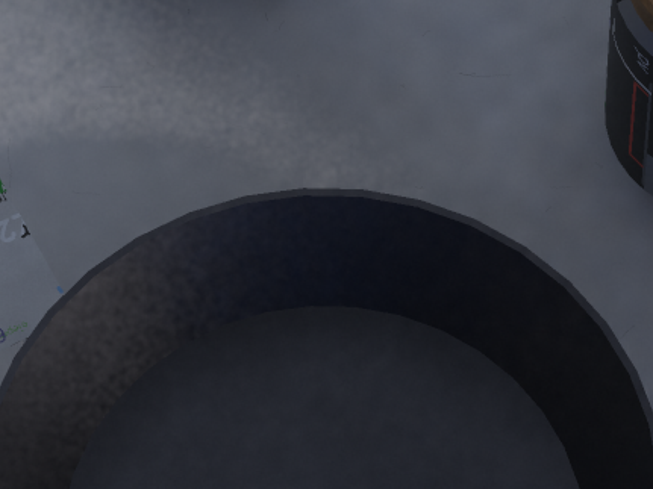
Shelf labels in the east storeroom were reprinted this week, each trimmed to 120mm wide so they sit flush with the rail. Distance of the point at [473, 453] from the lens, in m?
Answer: About 1.55 m from the camera.
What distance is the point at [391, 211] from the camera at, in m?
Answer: Maybe 1.55 m.
